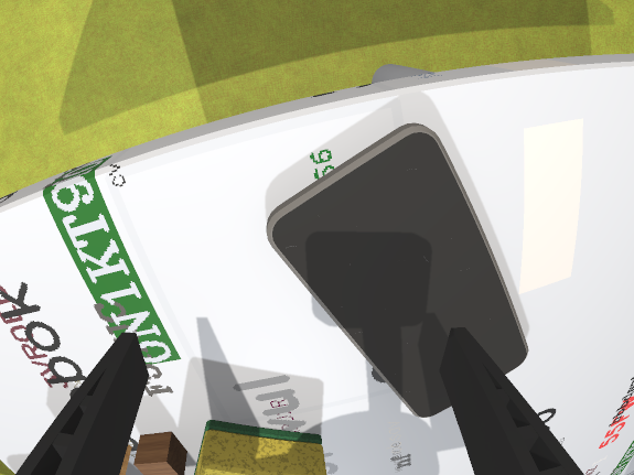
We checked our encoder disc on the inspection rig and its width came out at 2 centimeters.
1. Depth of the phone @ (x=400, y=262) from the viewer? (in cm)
15.8
